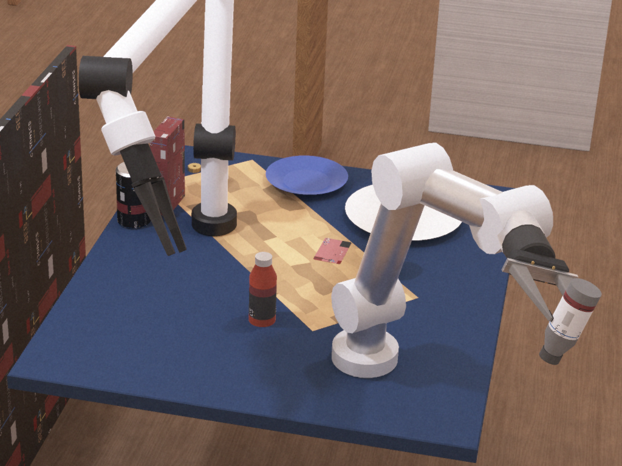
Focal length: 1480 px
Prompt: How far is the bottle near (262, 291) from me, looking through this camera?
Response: 2.59 m

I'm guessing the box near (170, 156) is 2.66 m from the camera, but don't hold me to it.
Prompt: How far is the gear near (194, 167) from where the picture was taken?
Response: 3.12 m

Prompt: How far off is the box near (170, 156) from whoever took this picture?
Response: 2.9 m

